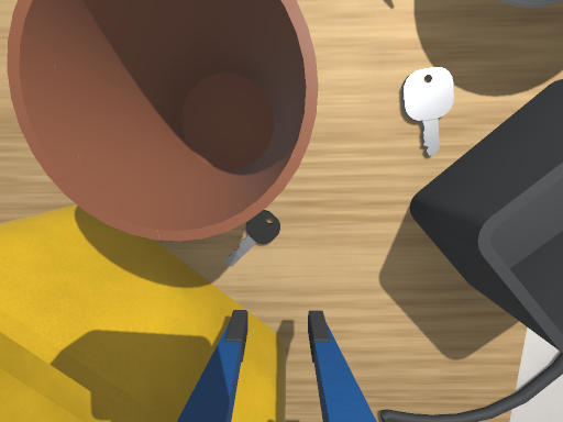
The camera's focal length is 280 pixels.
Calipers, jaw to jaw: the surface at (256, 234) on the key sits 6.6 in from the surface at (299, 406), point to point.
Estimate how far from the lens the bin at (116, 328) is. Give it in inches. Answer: About 5.6 in.
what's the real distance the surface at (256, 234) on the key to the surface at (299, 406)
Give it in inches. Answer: 6.6 in.
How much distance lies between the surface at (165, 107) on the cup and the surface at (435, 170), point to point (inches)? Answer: About 7.6 in.
